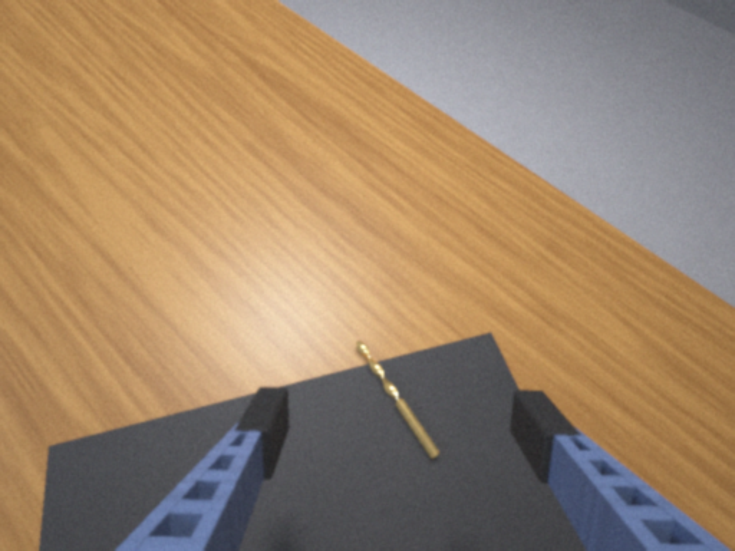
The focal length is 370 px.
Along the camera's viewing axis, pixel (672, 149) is 188.5 centimetres out.
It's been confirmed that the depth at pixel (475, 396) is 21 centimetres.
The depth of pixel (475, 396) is 21 centimetres.
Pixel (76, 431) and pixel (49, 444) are 1.1 centimetres apart.
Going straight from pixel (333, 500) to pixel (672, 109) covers 276.8 centimetres.
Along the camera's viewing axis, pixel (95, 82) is 29.4 centimetres out.
